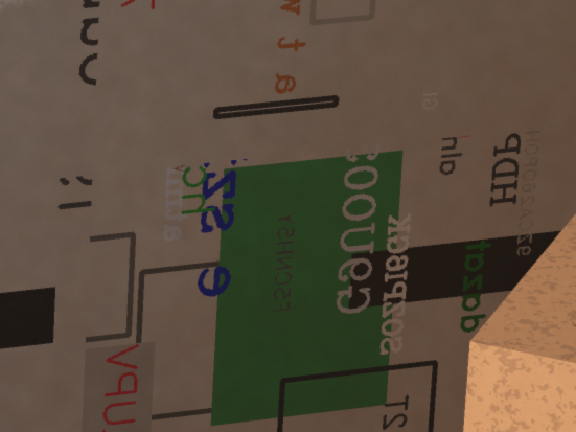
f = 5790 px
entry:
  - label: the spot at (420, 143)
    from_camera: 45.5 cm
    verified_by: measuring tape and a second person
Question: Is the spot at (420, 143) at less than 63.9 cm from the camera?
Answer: Yes.

